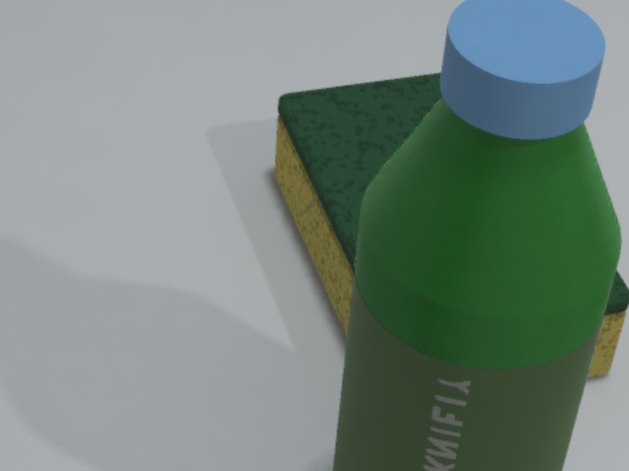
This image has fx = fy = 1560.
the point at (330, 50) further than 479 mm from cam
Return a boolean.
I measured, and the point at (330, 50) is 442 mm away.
false
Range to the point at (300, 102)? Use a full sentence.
Along the camera's viewing axis, the point at (300, 102) is 381 mm out.
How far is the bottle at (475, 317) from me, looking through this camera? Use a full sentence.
In camera coordinates, the bottle at (475, 317) has a depth of 246 mm.
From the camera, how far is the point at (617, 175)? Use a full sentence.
The camera is separated from the point at (617, 175) by 409 mm.
